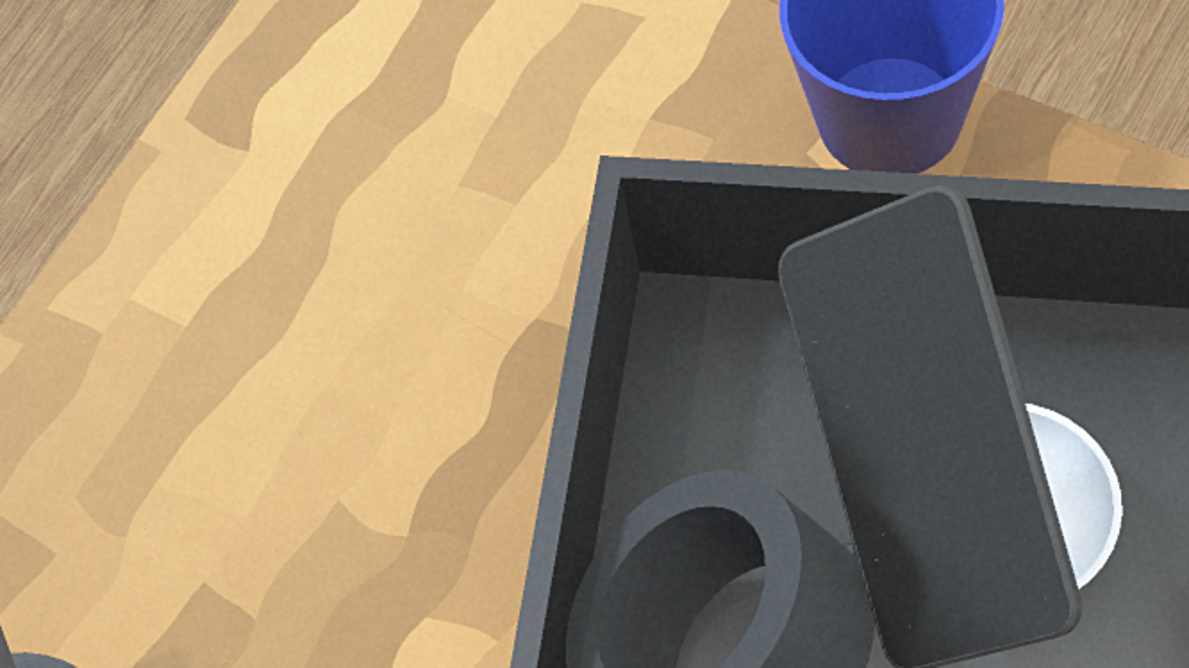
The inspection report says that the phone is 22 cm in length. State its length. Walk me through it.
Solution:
Actual size ≈ 22.0 cm (as stated)
There's nothing to calculate: the length is 22.0 cm.
